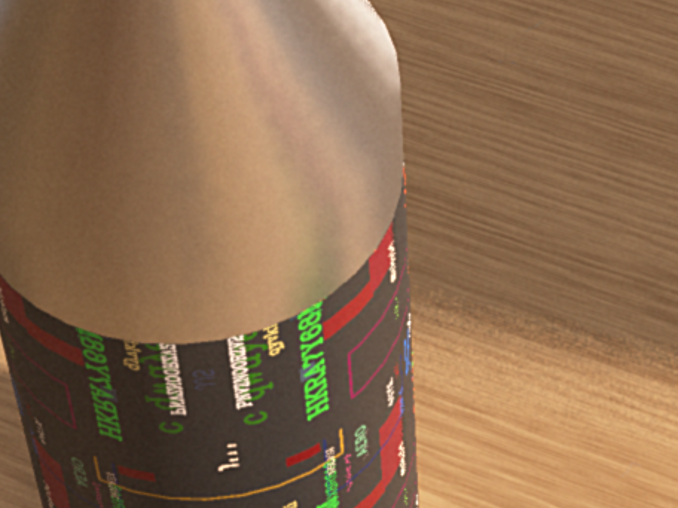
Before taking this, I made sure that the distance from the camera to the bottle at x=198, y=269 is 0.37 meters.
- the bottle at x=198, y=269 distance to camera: 0.37 meters
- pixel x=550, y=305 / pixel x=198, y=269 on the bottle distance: 0.165 meters
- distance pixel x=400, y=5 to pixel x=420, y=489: 0.126 meters
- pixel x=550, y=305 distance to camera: 0.523 meters
